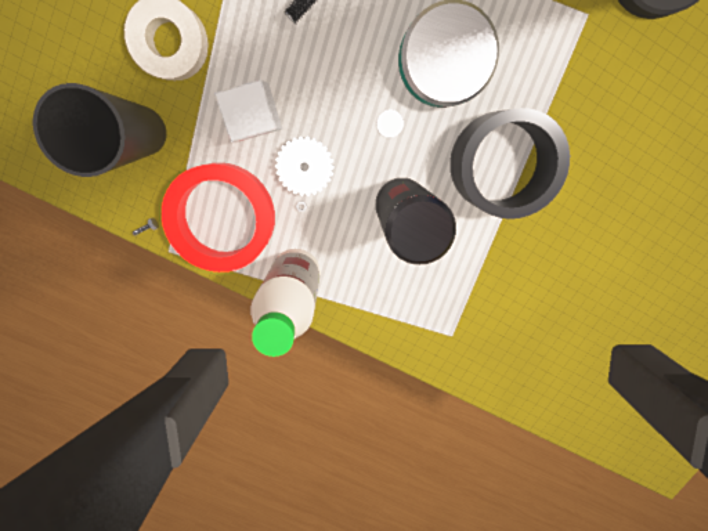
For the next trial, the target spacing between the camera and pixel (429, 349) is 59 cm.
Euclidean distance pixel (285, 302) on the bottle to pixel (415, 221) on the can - 11.7 cm
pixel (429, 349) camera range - 50.7 cm
